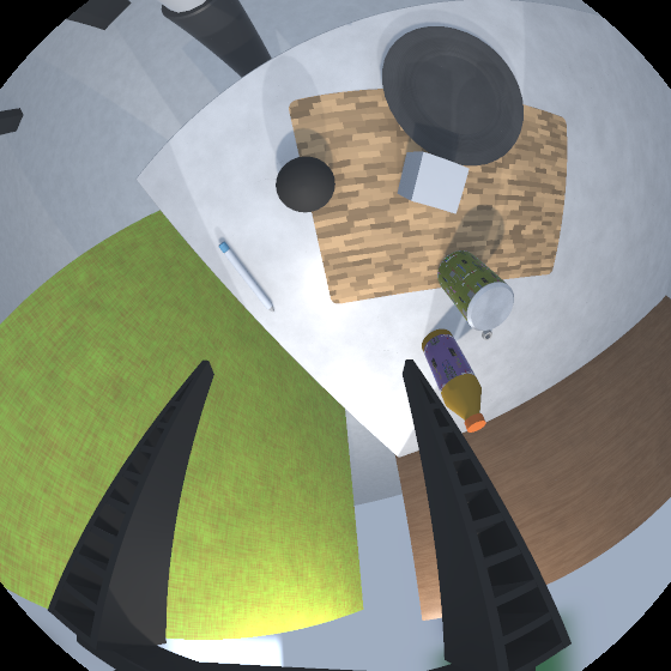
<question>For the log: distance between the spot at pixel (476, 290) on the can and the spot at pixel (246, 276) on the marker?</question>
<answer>Close to 305 mm.</answer>
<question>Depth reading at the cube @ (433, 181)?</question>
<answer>Maybe 234 mm.</answer>
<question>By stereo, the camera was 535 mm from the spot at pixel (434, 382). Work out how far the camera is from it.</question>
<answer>535 mm, as you mentioned.</answer>
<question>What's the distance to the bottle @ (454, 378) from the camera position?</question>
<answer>356 mm from the camera.</answer>
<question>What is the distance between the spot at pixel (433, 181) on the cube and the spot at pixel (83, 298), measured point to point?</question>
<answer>I get 530 mm.</answer>
